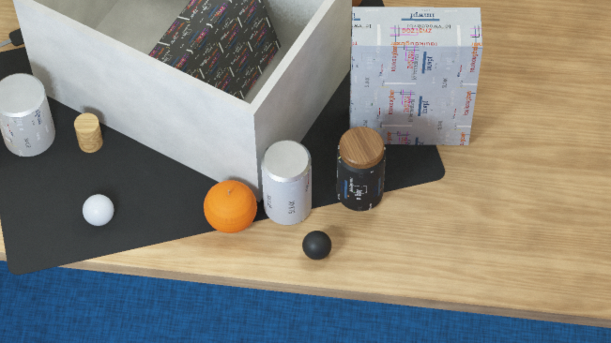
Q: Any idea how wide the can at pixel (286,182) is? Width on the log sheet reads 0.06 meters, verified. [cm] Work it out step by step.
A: Actual size ~ 6.0 cm (from the question)
Answer: 6.0 cm
